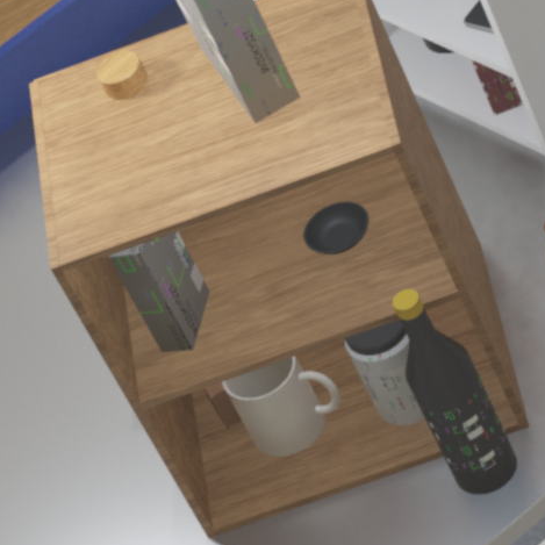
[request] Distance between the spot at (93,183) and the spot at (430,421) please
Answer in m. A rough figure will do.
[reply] approximately 0.5 m
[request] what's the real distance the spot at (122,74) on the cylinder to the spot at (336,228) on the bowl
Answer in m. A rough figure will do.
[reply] approximately 0.3 m
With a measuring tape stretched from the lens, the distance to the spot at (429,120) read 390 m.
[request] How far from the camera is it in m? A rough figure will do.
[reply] About 4.1 m, going by the photo. Is 390 m a typo?
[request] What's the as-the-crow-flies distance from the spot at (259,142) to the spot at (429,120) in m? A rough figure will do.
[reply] approximately 0.7 m
